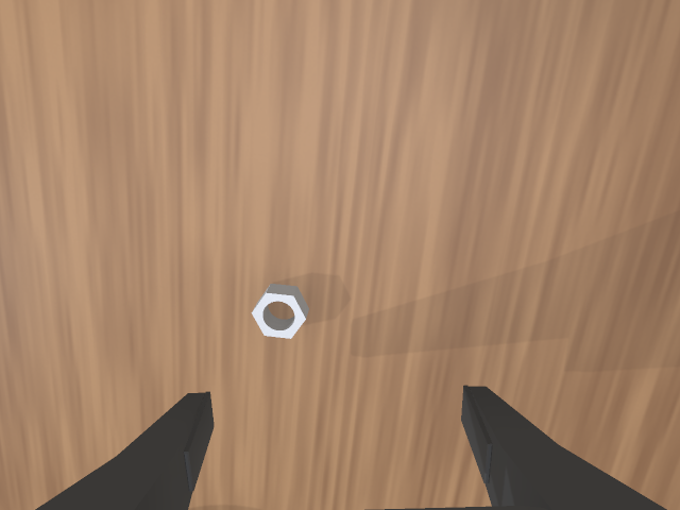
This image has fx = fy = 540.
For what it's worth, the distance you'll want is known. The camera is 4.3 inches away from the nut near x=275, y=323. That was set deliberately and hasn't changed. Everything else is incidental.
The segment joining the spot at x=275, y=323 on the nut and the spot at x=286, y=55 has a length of 2 inches.
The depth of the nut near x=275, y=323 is 4.3 inches.
